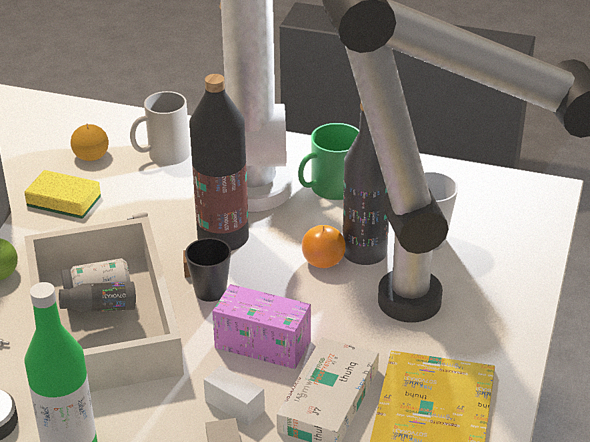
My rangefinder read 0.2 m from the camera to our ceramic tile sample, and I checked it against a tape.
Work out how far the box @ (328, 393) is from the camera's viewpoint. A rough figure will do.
Looks like 1.7 m.
